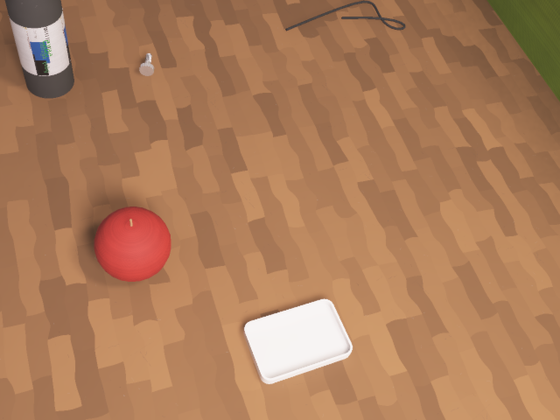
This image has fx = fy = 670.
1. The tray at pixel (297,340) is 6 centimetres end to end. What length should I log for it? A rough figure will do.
6 centimetres
